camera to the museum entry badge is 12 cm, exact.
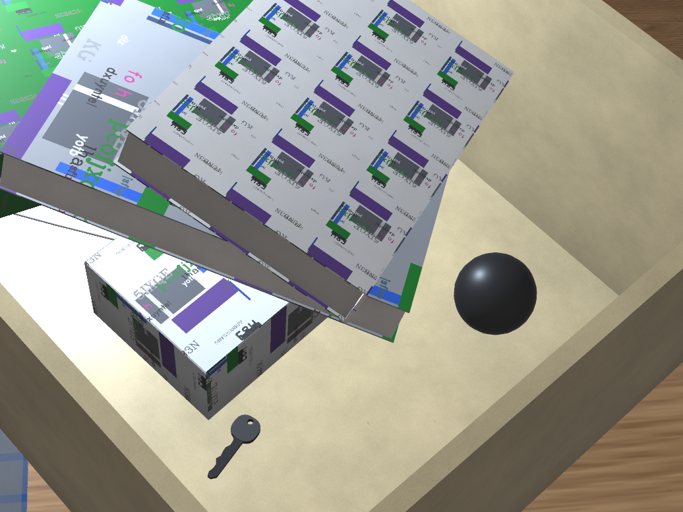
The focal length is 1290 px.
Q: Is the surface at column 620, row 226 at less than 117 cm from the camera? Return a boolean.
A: true
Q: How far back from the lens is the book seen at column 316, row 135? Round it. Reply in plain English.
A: Seen from the camera, the book seen at column 316, row 135 lies at a depth of 71 cm.
